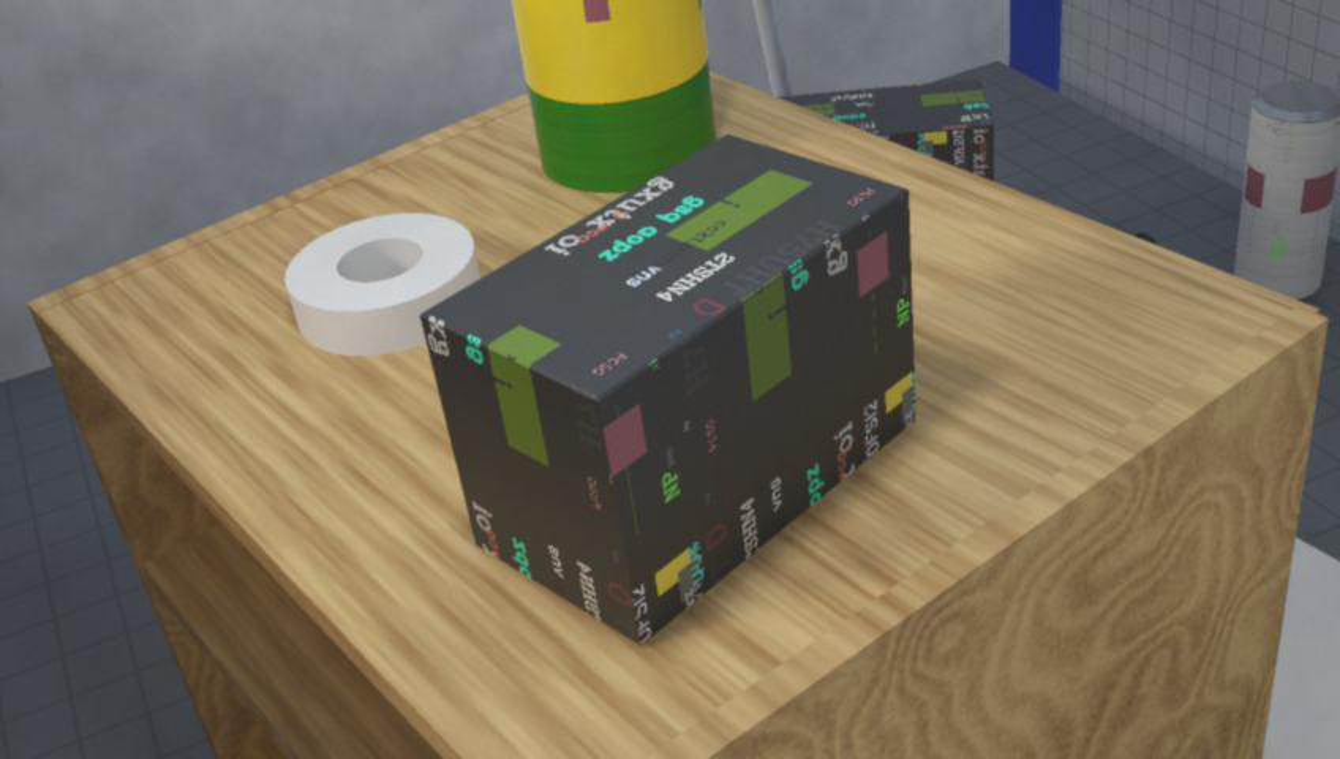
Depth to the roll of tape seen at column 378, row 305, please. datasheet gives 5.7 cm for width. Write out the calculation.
Real size = 5.7 cm (as stated)
Opposite edges: (293, 307), (476, 261)
Size in pixels = sqrt((476 - 293)^2 + (307 - 261)^2) = 189 px
Focal length: about 1540 px
Distance from the camera = focal length * real size / size in pixels = 1540 * 5.7 / 189 = 46.4 cm
